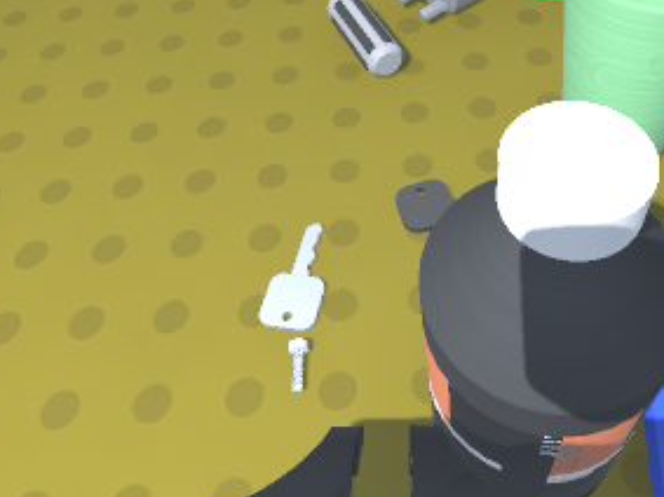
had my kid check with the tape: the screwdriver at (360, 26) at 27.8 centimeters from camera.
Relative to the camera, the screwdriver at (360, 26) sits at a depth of 27.8 centimeters.
